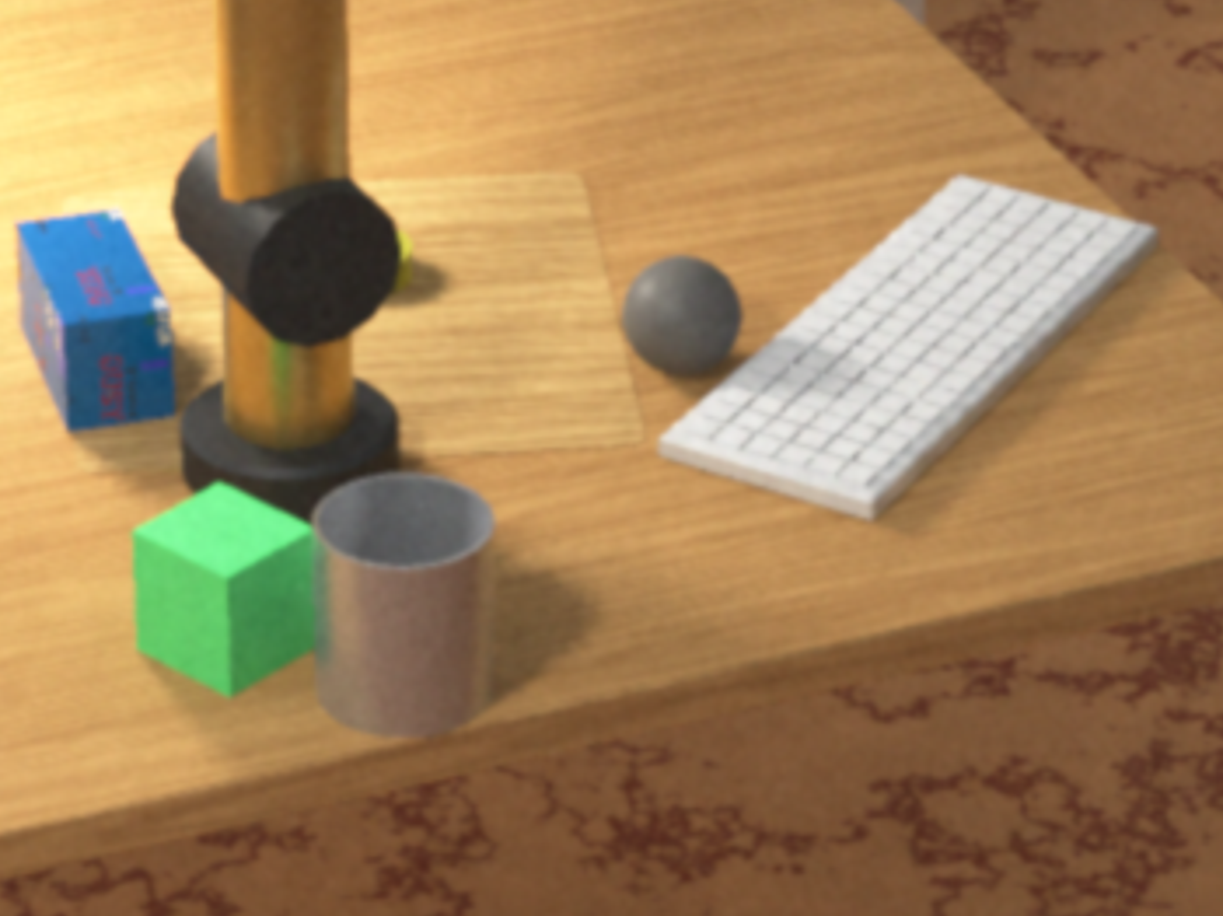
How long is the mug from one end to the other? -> 13 cm
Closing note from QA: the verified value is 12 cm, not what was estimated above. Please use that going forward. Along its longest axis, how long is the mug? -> 12 cm
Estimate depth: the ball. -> 255 cm
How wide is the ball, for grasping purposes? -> 6 cm
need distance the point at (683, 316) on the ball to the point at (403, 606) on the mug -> 33 cm
